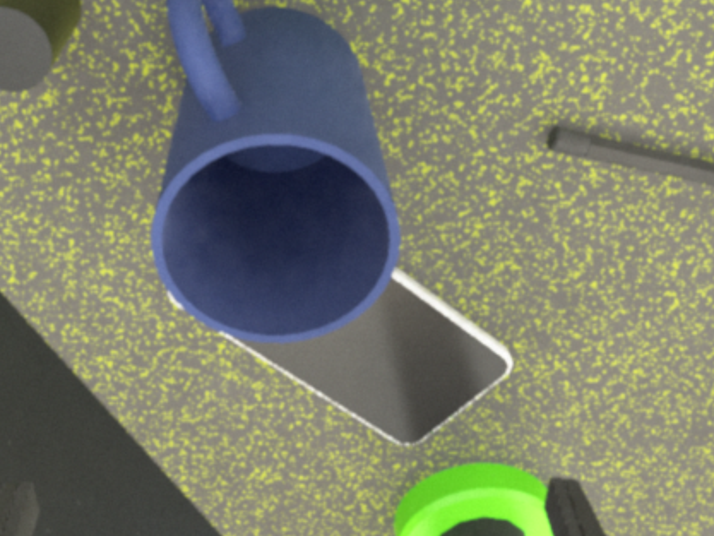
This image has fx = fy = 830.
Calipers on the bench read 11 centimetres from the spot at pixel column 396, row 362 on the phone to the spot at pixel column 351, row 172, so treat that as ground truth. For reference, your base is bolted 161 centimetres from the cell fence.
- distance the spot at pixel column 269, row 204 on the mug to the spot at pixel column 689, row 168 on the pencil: 15 centimetres
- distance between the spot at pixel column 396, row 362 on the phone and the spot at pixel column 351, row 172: 11 centimetres
